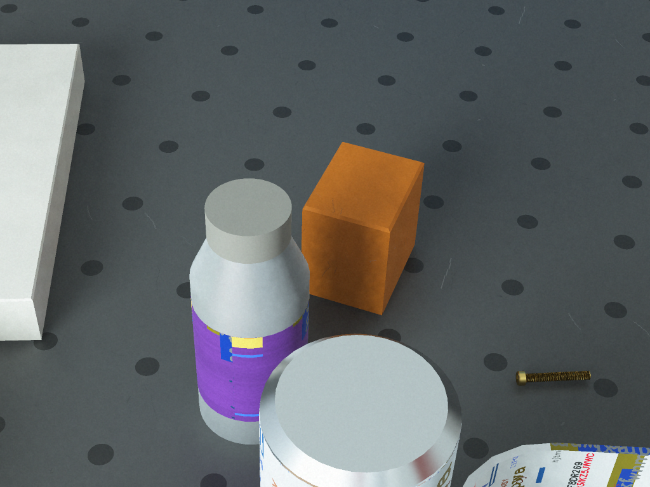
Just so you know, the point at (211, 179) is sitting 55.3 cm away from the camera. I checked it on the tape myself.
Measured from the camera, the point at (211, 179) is 55.3 cm away.
